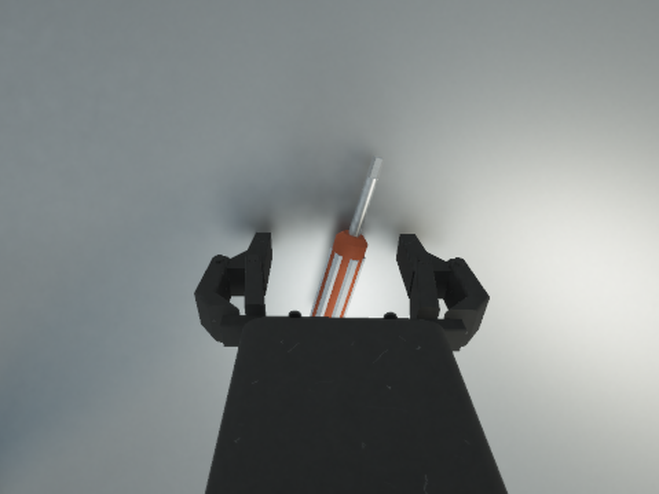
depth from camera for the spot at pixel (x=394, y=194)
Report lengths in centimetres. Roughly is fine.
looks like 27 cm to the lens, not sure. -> About 18 cm
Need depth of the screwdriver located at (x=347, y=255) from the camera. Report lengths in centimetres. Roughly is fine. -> About 17 cm
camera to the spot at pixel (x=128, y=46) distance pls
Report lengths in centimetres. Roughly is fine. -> About 15 cm
